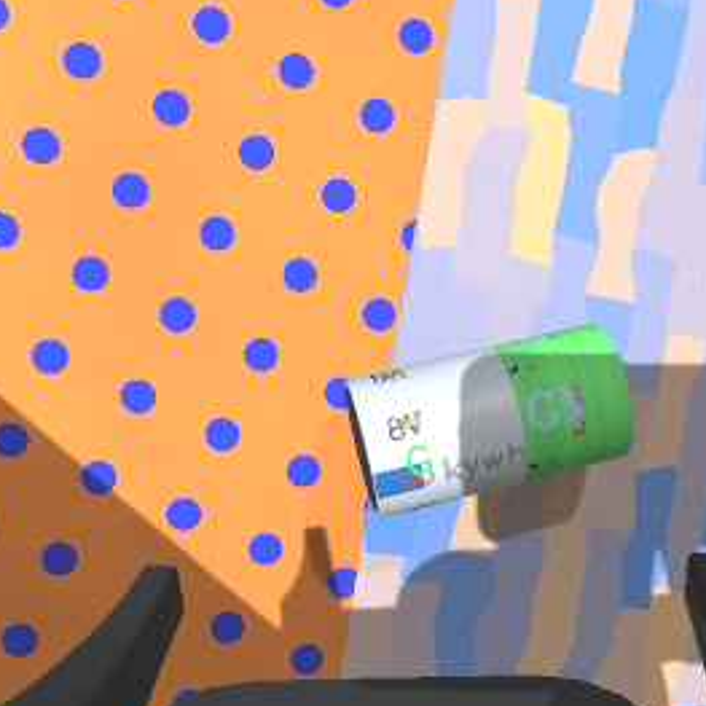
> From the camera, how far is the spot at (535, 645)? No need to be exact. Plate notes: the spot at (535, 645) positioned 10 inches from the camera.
The depth is 10 inches.
